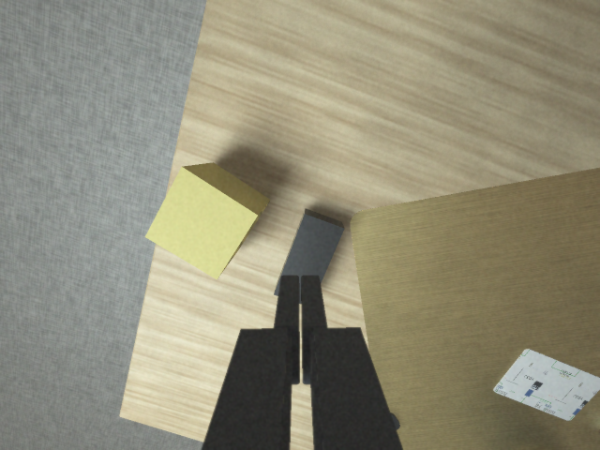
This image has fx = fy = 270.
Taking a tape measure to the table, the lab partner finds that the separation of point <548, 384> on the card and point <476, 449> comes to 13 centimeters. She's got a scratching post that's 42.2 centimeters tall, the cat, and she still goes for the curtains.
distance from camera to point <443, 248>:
29 centimeters
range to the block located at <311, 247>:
26.9 centimeters
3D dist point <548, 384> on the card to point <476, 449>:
13 centimeters
